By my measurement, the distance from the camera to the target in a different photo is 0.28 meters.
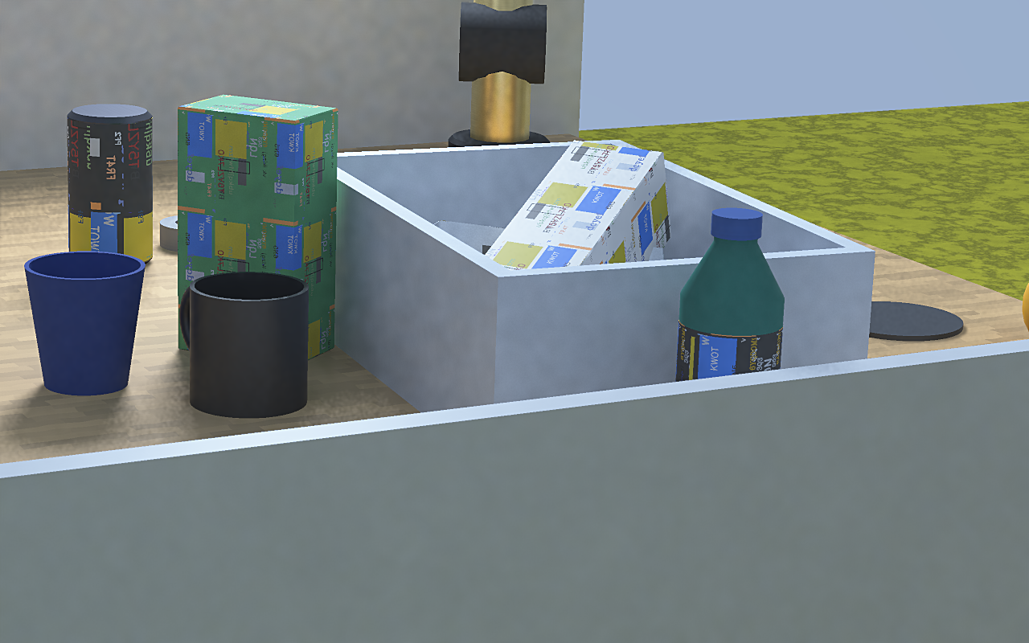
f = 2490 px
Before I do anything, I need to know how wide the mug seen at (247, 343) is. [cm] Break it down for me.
Depth ≈ 160.6 cm
Opposite edges: (186, 345), (307, 345)
Size in pixels = 307 − 186 = 121 px
Real size = depth × size in pixels ÷ focal length = 160.6 × 121 ÷ 2490 = 7.8 cm
